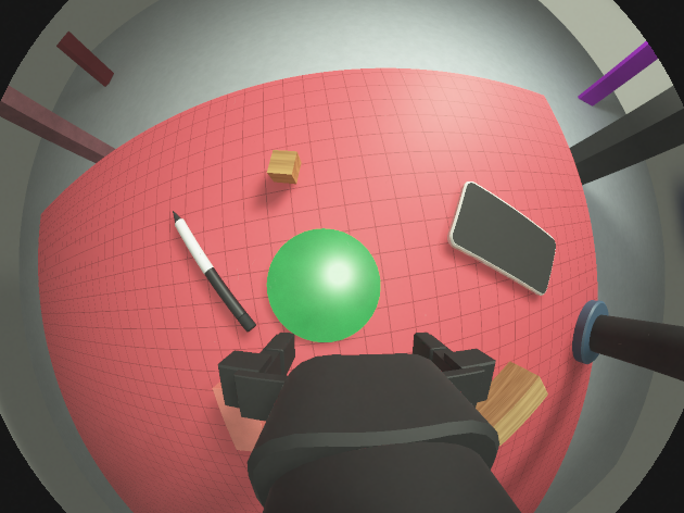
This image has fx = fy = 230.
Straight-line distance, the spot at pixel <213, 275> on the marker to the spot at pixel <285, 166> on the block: 111 millimetres.
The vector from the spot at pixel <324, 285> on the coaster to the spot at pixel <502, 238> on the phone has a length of 171 millimetres.
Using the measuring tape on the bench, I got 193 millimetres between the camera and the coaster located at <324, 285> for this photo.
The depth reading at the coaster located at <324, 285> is 193 millimetres.
